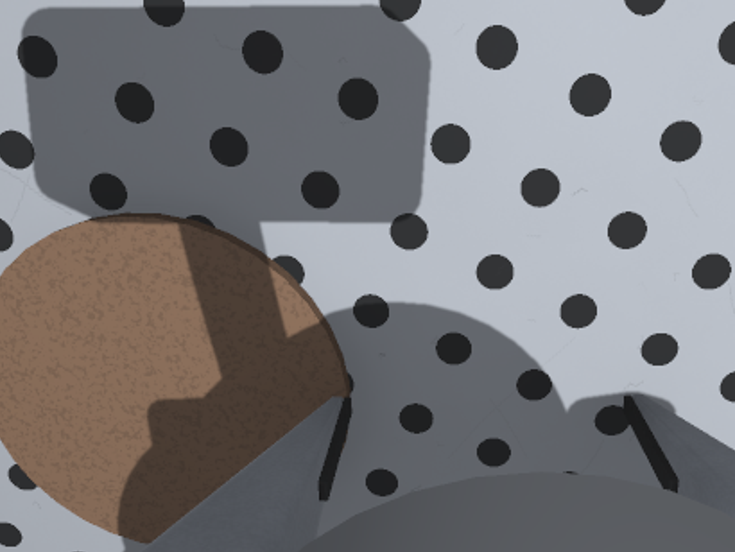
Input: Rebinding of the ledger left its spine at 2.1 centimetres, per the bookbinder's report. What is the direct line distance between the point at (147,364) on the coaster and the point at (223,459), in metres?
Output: 0.033 meters
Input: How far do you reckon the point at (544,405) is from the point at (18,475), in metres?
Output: 0.152 meters
